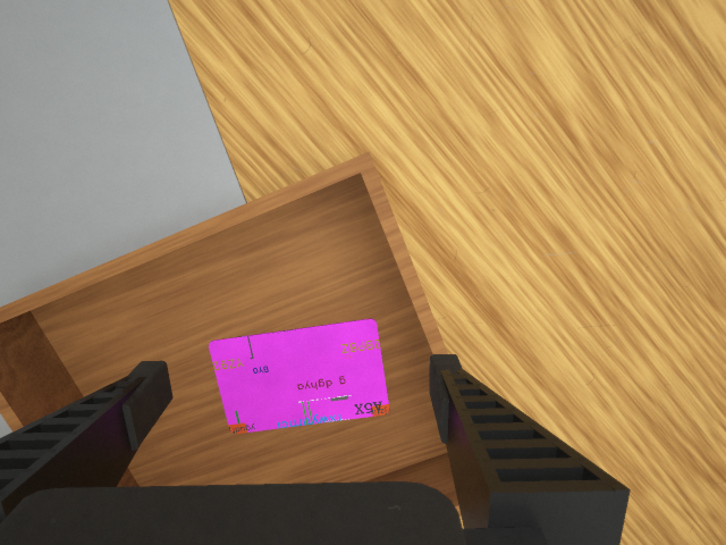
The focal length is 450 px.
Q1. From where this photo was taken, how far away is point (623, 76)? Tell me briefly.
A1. 8 inches from the camera.

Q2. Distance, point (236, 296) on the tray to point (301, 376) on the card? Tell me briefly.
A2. Approximately 2.1 inches.

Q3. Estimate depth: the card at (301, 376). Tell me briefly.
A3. About 9.2 inches.

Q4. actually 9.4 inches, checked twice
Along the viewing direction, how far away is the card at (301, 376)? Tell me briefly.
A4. 9.4 inches from the camera.

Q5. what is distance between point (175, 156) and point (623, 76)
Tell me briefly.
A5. It comes to 8.3 inches.

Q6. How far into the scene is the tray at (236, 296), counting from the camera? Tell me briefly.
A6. It's 9 inches away.

